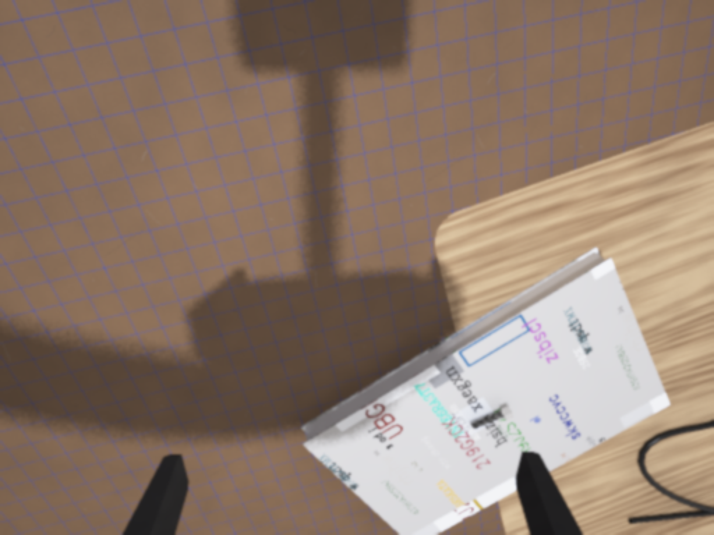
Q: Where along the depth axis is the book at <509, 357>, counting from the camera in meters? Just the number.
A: 0.297
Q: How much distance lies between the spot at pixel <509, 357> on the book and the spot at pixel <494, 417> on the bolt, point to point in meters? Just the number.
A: 0.042
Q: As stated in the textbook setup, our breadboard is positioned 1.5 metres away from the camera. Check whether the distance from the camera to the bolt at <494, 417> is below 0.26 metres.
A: No
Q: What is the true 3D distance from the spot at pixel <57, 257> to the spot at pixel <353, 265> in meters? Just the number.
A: 0.141
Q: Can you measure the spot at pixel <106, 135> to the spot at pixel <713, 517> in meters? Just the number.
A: 0.554
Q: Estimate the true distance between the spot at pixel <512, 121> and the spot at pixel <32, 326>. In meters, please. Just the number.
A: 0.256
